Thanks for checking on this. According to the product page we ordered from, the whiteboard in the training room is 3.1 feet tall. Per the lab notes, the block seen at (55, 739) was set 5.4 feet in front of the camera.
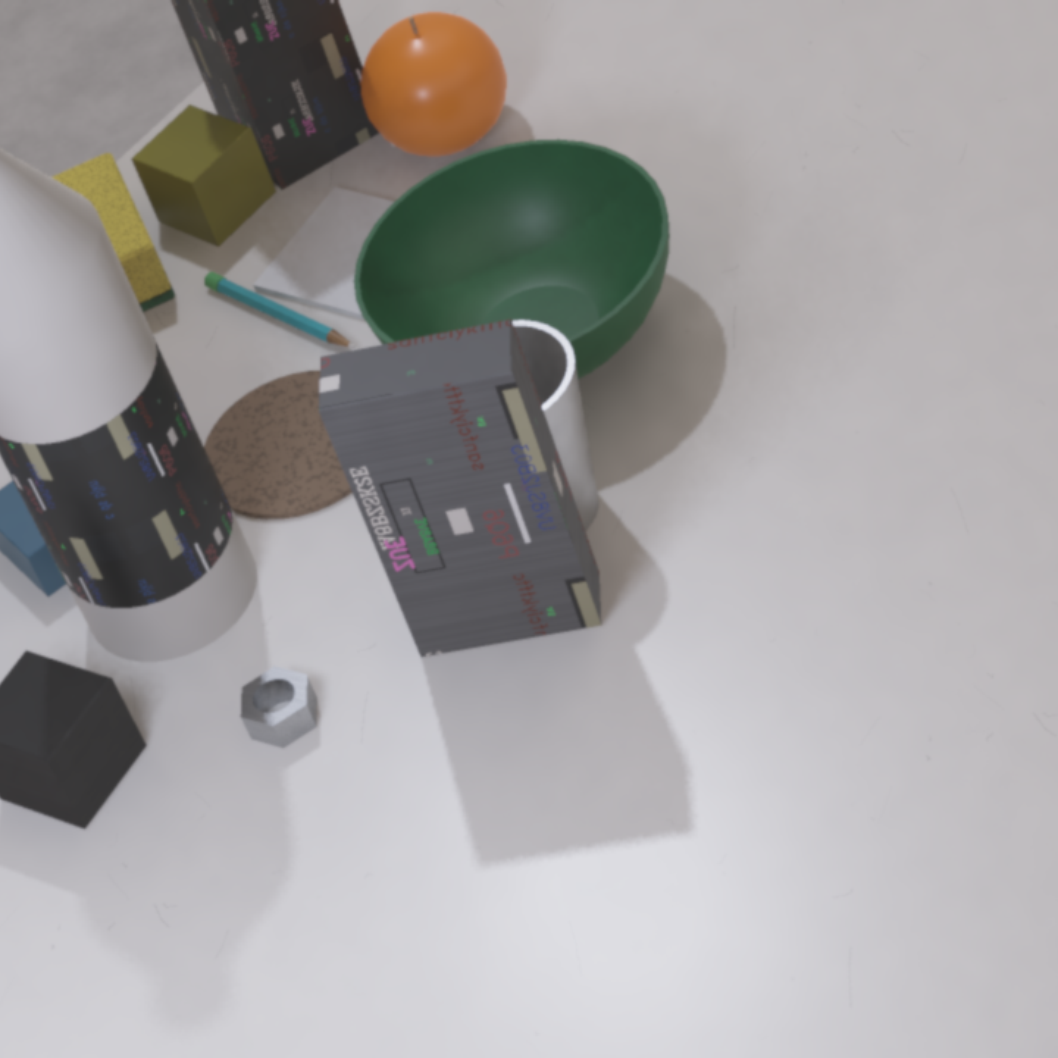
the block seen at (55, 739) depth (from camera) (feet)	5.4
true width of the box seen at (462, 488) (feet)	0.3
